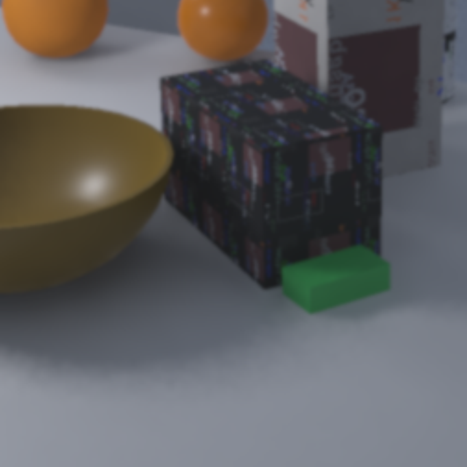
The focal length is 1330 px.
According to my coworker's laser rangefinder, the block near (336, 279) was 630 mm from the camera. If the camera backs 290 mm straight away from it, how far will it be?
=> 920 mm
